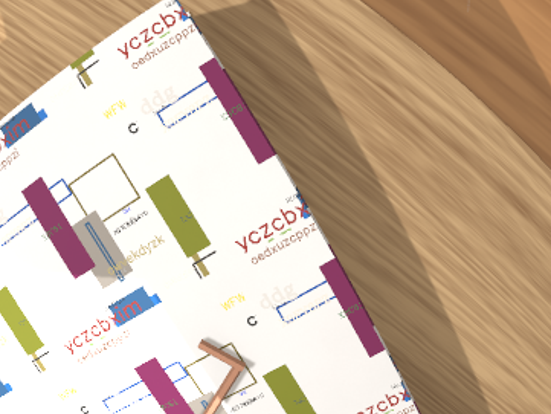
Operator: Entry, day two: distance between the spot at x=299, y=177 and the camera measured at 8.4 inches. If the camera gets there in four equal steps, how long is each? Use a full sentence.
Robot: That would be 2.1 inches.
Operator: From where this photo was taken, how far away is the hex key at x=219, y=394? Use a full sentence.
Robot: Seen from the camera, the hex key at x=219, y=394 lies at a depth of 7.6 inches.
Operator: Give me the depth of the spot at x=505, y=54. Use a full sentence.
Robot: Relative to the camera, the spot at x=505, y=54 sits at a depth of 8.1 inches.
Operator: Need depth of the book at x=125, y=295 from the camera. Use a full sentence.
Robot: In camera coordinates, the book at x=125, y=295 has a depth of 7.6 inches.
